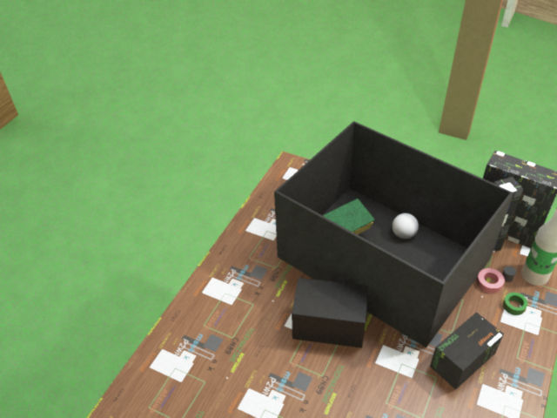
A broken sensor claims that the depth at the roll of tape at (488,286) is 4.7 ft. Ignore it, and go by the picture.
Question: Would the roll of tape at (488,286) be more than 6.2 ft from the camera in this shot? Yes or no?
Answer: no

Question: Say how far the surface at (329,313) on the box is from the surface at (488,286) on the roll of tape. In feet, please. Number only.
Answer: 1.3

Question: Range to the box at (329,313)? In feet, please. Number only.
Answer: 4

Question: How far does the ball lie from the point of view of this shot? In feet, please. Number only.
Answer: 4.7

